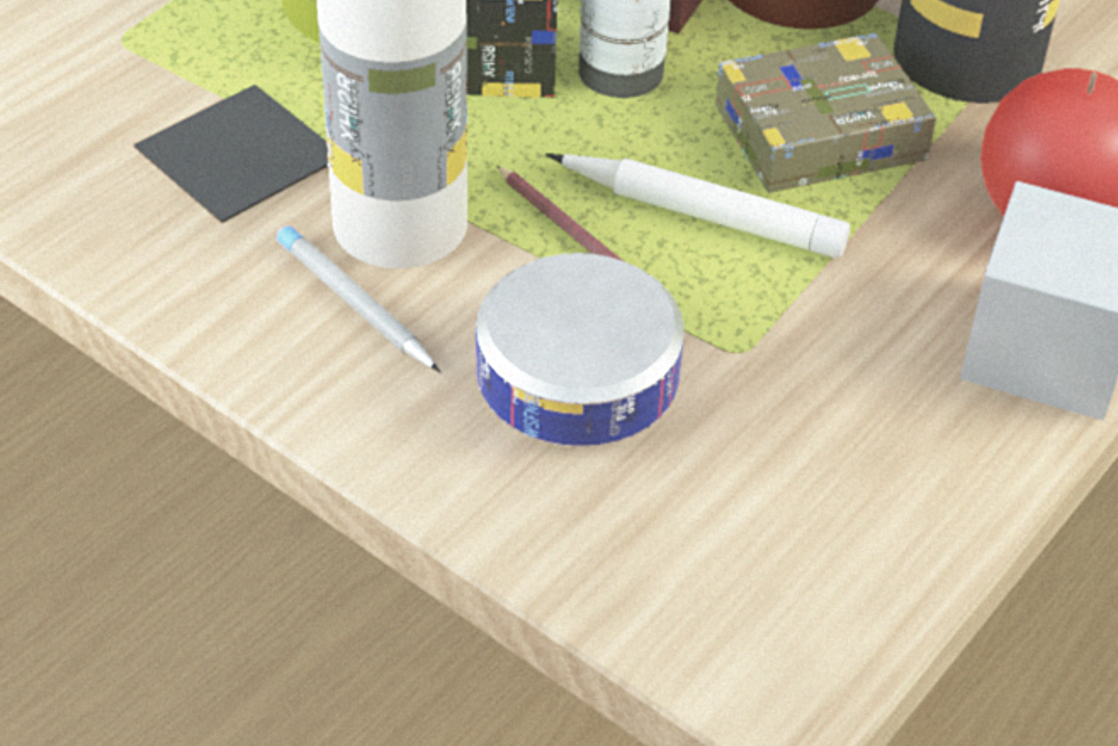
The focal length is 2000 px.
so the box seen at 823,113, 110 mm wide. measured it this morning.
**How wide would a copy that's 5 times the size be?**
550 mm

